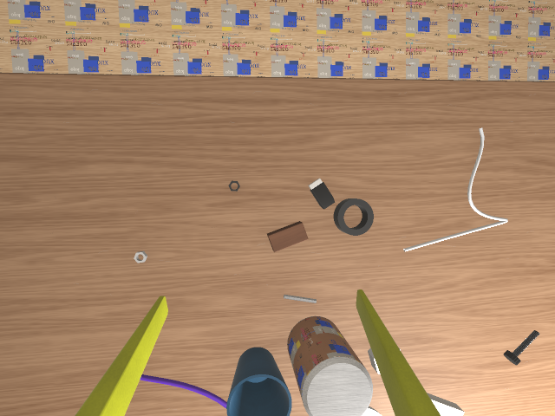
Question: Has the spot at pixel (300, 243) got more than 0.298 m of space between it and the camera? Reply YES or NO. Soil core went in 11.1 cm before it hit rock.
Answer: YES

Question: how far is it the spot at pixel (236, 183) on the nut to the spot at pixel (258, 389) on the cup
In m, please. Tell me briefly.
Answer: Close to 0.267 m.

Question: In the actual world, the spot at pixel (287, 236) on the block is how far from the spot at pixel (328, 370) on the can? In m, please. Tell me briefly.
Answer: The distance is about 0.154 m.

